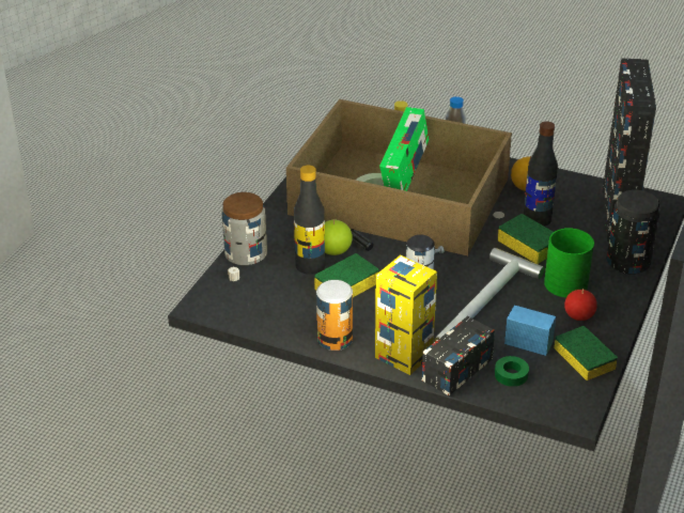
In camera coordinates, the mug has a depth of 242 centimeters.
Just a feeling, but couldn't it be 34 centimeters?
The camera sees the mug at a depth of 242 centimeters.
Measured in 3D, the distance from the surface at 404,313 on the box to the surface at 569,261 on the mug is 39 centimeters.
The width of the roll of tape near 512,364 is 6 centimeters.
